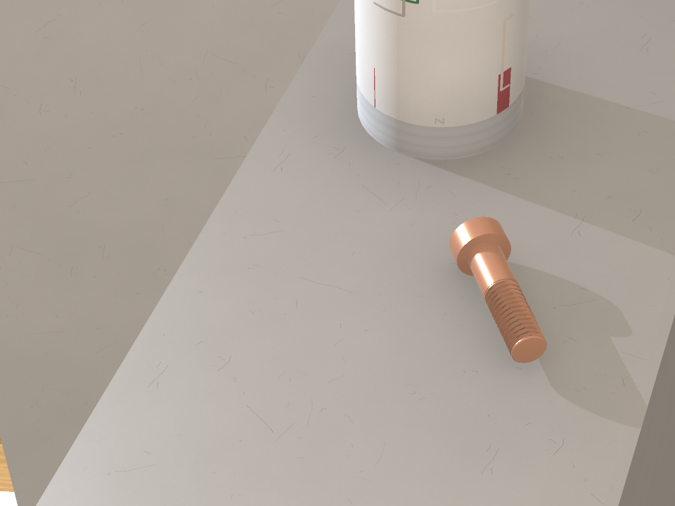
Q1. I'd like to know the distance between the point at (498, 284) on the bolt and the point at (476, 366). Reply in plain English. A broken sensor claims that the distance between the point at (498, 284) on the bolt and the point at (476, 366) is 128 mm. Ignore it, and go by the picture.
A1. 27 mm or so.

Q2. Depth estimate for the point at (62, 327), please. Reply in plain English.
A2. Depth: 900 mm.

